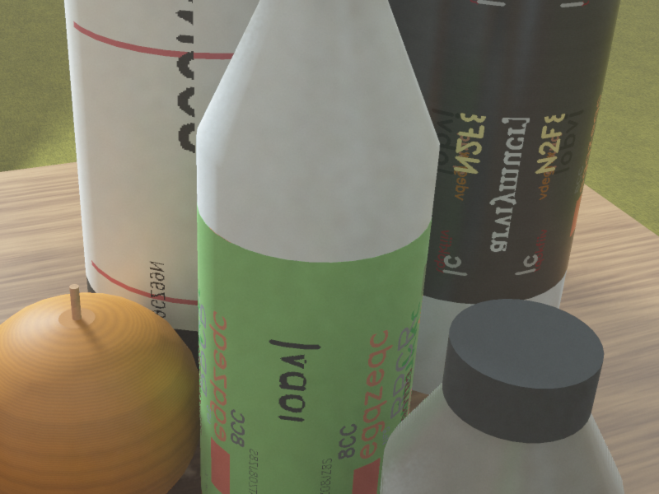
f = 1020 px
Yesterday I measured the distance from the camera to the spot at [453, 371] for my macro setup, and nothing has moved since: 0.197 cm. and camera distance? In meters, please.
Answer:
0.197 cm can't be right. It looks like about 0.197 meters.
